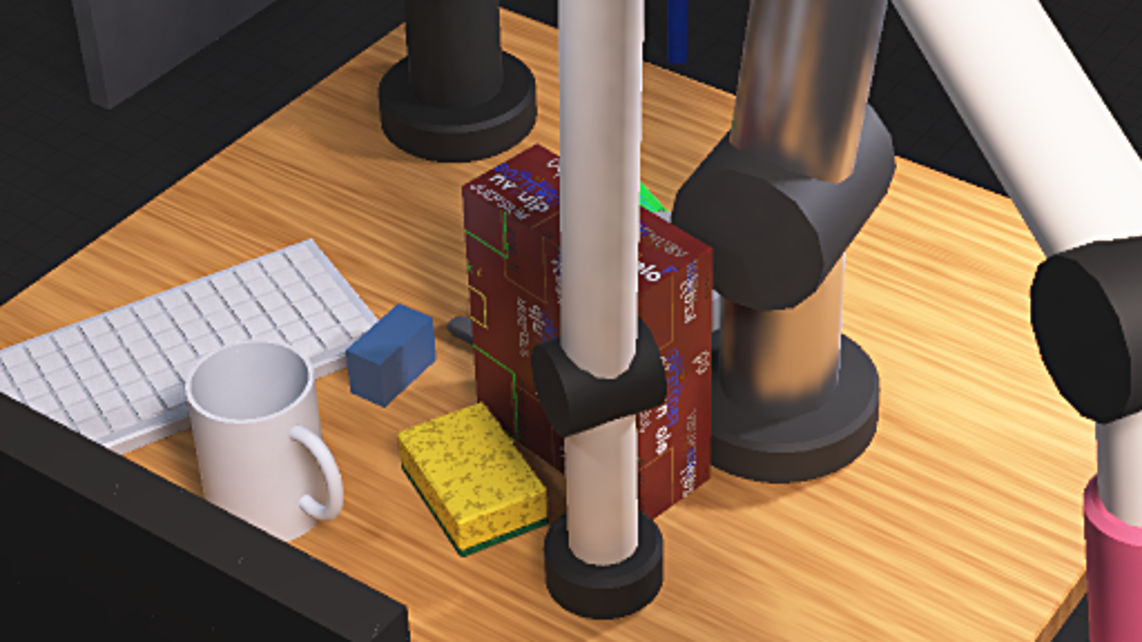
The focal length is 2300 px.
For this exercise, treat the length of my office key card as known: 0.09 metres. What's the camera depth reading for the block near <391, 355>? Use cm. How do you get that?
Physical size ~ 7.1 cm
Opposite edges: (351, 390), (431, 320)
Size in the image = sqrt((431 - 351)**2 + (390 - 320)**2) = 106 px
Distance from the camera = focal length * physical size / size in the image = 2300 * 7.1 / 106 = 154.1 cm
